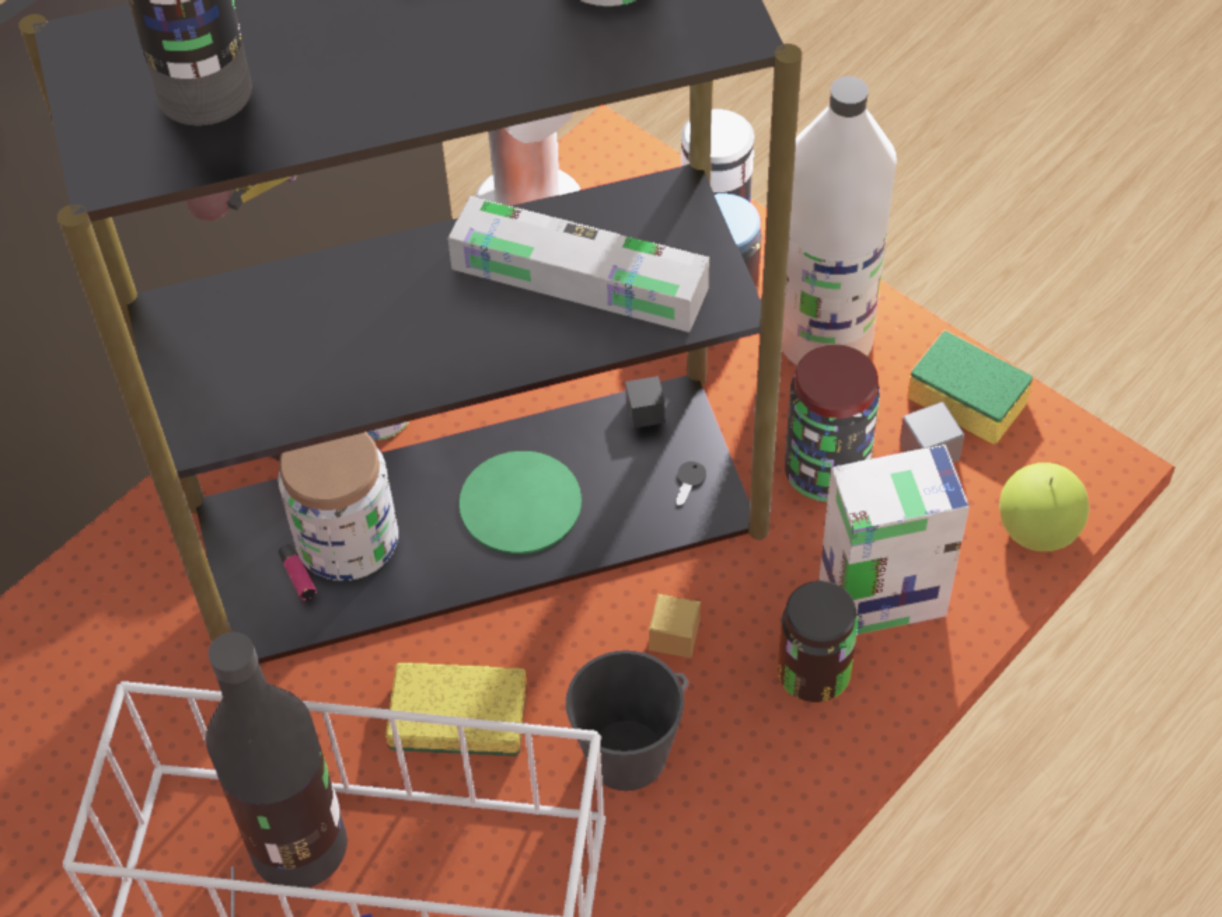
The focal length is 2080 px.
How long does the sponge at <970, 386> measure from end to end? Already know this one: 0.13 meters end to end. 0.13 meters.
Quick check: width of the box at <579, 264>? Approximately 0.07 meters.
